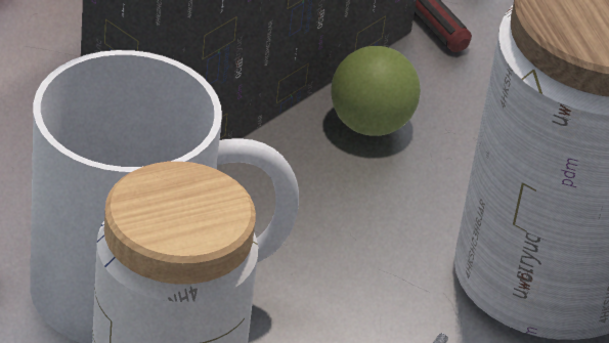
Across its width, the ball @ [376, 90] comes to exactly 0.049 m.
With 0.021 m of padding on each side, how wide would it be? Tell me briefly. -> That would be 0.091 m.
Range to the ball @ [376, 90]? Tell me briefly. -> 1.294 m.
